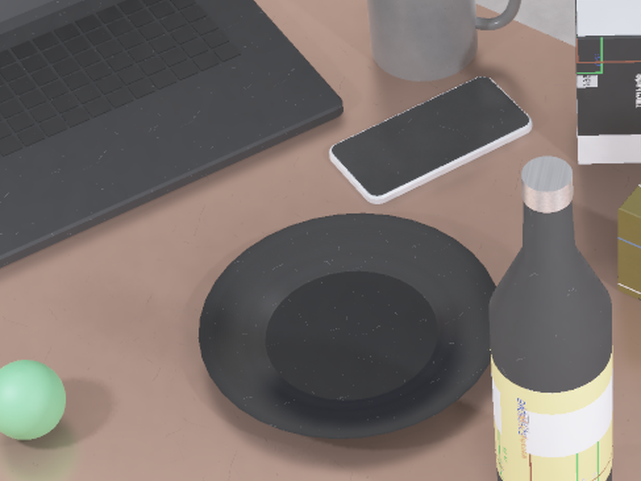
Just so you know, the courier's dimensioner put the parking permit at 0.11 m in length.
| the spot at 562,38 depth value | 3.22 m |
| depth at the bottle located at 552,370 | 1.53 m |
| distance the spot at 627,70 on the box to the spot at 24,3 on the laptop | 0.51 m |
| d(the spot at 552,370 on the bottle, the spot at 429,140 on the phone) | 0.42 m |
